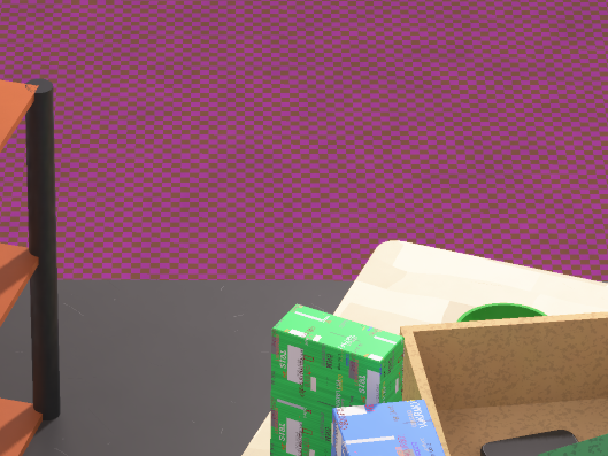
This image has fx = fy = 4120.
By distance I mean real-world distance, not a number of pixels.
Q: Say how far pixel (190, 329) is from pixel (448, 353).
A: 0.23 meters.
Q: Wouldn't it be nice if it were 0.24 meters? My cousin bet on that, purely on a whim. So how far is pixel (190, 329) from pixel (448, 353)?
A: 0.23 meters.
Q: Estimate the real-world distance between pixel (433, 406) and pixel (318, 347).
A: 0.14 meters.
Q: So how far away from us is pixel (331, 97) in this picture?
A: 5.05 meters.
